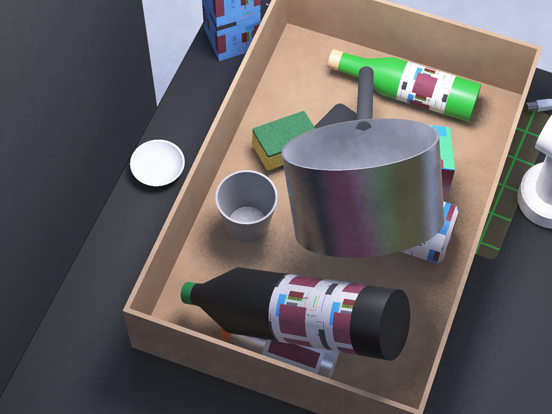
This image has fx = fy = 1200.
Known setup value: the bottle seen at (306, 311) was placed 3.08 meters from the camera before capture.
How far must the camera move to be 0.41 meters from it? 2.67 meters
